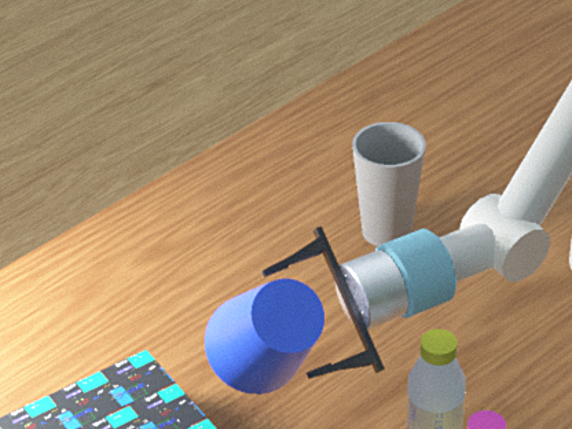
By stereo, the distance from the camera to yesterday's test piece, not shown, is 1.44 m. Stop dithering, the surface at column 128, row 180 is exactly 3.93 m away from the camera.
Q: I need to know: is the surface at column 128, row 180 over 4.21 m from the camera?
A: no
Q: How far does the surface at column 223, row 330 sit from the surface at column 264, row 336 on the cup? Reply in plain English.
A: 0.09 m
